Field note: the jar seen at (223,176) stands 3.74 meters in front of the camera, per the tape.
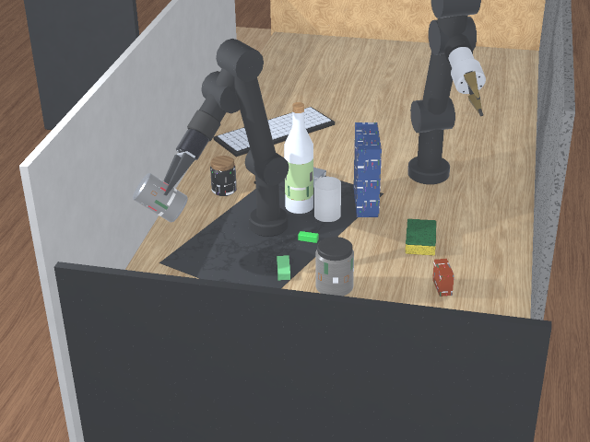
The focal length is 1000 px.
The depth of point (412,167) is 3.87 meters.
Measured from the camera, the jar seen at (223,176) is 3.74 meters away.
